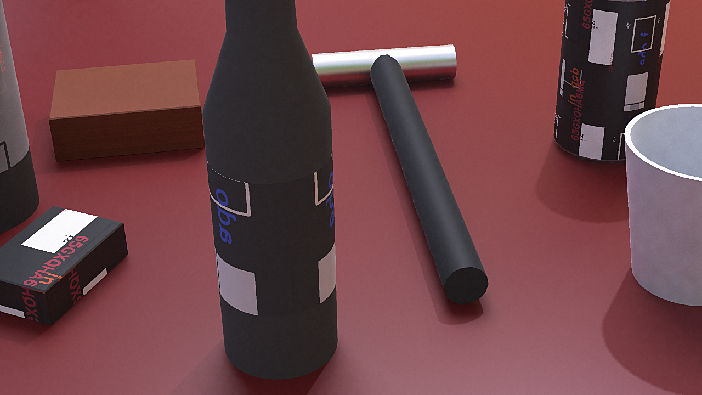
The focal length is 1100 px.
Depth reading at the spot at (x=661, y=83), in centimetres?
85 centimeters

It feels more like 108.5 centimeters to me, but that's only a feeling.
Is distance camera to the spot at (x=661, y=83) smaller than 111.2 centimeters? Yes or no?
yes

